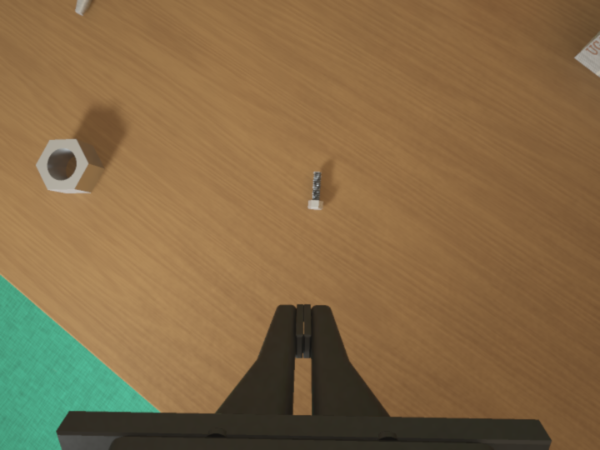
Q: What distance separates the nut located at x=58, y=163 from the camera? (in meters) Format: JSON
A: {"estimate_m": 0.273}
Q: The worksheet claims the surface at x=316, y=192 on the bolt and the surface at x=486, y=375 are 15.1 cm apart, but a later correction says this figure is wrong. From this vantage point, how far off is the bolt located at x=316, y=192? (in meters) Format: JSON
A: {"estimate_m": 0.248}
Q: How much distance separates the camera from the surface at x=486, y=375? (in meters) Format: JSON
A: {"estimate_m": 0.233}
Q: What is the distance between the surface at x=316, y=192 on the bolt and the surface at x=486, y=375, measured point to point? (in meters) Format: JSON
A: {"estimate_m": 0.142}
